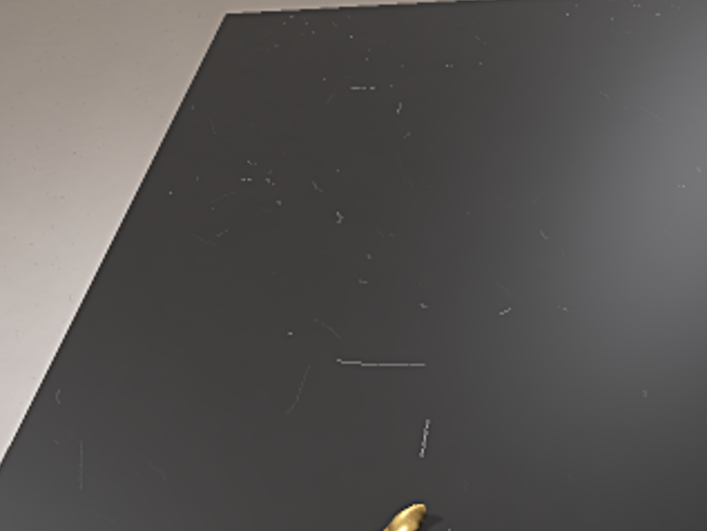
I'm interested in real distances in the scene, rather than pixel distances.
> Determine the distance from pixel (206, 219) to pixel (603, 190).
approx. 0.245 m
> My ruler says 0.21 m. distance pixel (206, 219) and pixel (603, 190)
0.21 m
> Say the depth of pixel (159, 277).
approx. 0.298 m
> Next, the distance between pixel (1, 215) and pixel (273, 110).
approx. 1.708 m
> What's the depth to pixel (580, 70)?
approx. 0.488 m
